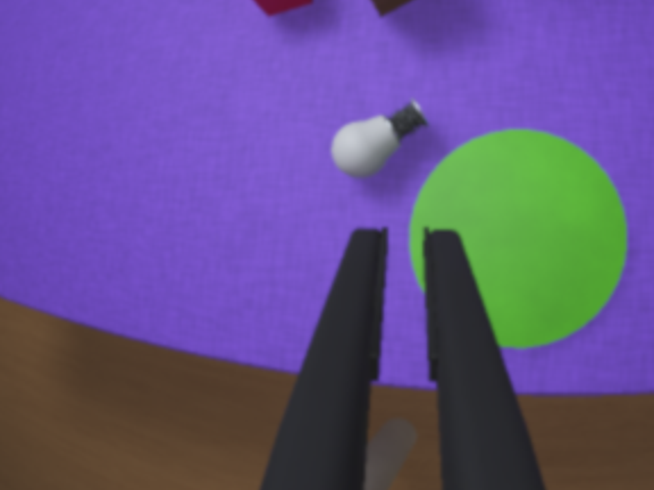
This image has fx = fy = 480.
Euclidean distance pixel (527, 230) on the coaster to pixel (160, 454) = 150.7 centimeters
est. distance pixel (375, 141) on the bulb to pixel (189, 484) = 146.2 centimeters
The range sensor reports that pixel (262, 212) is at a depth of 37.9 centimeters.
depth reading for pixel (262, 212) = 37.9 centimeters
